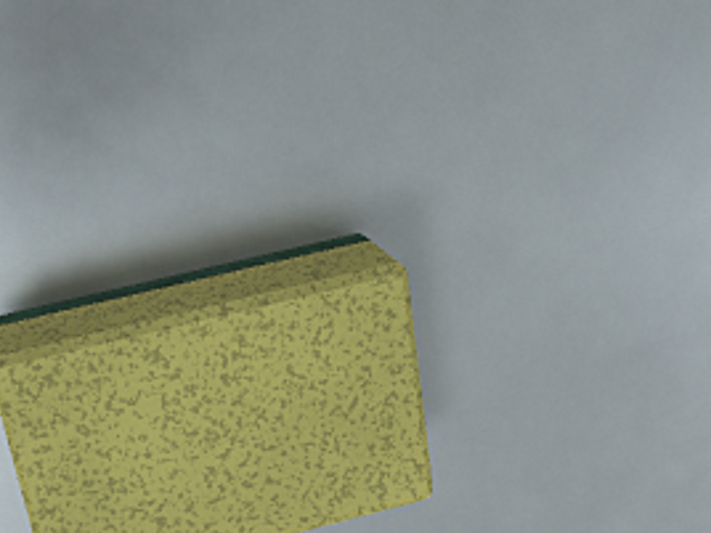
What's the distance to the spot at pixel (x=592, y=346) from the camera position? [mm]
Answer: About 272 millimeters
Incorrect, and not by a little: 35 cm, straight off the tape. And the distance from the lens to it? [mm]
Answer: 350 millimeters
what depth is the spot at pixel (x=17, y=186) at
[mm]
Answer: About 273 millimeters
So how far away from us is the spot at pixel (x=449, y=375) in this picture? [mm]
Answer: About 336 millimeters
